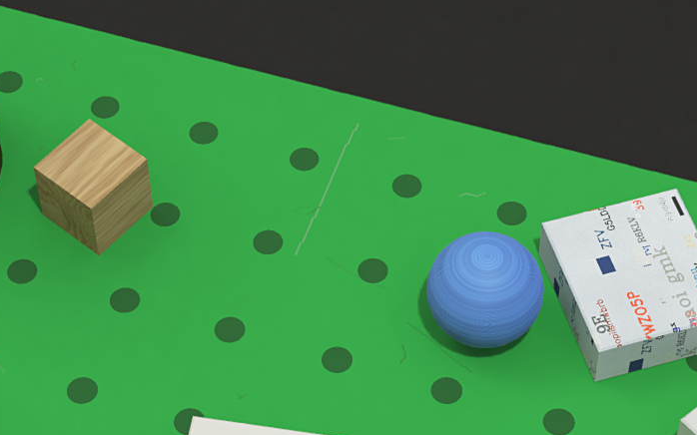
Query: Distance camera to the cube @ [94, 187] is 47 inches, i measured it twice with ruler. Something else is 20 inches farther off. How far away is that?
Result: 67 inches
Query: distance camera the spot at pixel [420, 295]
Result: 47 inches
